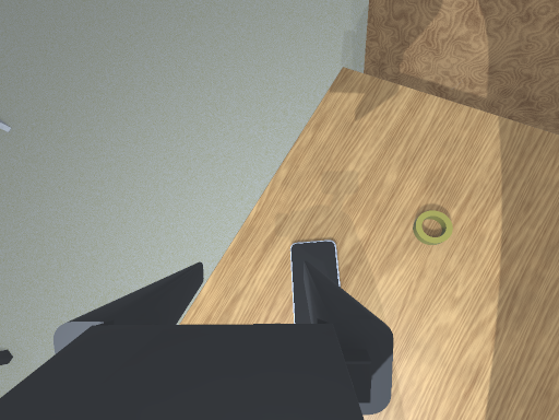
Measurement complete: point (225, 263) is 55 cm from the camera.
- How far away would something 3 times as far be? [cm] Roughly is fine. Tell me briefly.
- That comes to 165 cm.
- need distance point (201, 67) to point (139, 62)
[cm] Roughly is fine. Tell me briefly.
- Measured point to point, point (201, 67) and point (139, 62) are 66 cm apart.
